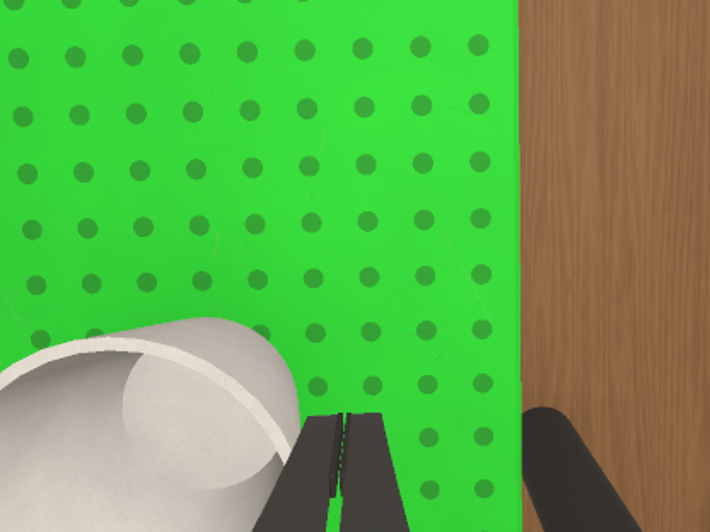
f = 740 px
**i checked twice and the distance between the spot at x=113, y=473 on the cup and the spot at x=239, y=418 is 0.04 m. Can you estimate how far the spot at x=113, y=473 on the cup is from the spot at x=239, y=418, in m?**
0.04 m

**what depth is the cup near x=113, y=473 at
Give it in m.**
0.23 m

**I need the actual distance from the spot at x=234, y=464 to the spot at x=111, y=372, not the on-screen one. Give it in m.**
0.05 m

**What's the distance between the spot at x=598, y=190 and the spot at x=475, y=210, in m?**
0.76 m

